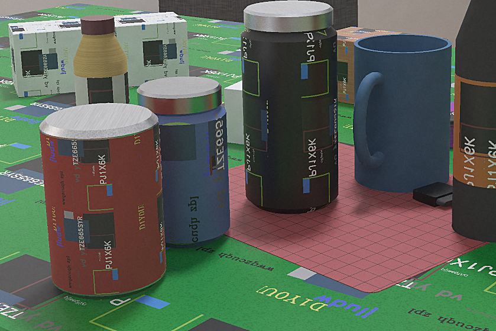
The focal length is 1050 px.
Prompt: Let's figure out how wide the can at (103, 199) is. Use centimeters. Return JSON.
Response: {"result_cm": 7.2}

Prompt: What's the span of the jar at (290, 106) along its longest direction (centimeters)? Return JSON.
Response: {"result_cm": 16.1}

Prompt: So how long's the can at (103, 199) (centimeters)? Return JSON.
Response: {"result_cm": 12.6}

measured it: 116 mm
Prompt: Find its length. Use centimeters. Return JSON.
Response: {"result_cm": 11.6}

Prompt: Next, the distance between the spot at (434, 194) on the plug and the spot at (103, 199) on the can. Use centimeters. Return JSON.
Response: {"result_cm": 26}

